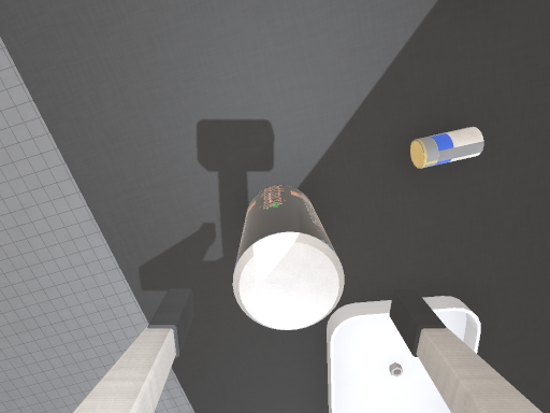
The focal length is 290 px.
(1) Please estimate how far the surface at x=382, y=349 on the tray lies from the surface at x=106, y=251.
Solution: 99.5 centimeters
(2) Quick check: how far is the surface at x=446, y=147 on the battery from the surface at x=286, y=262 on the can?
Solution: 17.8 centimeters
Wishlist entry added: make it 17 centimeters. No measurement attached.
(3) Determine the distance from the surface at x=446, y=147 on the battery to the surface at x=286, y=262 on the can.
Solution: 17.8 centimeters
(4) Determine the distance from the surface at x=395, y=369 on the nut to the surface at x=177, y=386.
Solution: 118.6 centimeters
